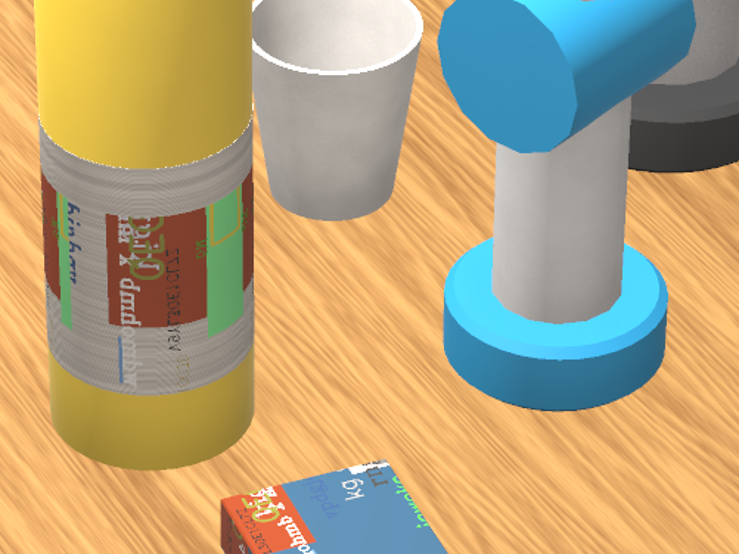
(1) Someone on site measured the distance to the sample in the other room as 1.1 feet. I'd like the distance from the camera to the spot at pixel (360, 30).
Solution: ~6.7 feet.
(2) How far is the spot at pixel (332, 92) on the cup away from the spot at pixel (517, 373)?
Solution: ~0.5 feet.
